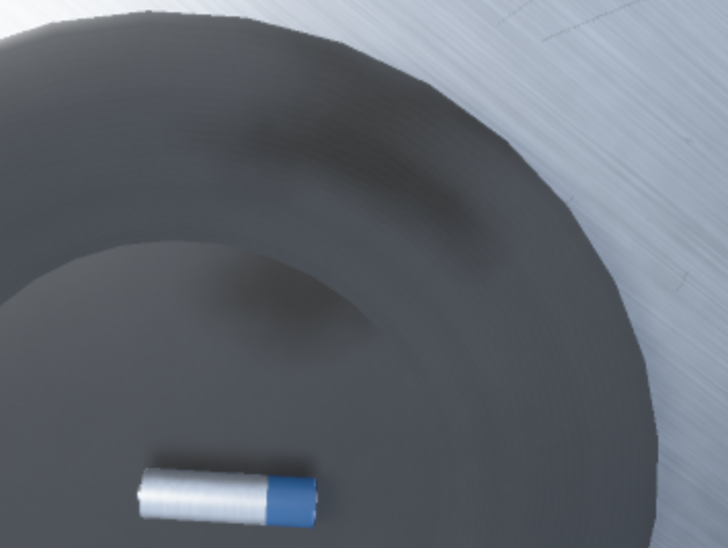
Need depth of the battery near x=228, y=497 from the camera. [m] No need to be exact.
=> I'd estimate 0.21 meters.
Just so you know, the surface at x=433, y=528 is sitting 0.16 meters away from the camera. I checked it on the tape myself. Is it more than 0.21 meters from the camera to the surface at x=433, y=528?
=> Nope.
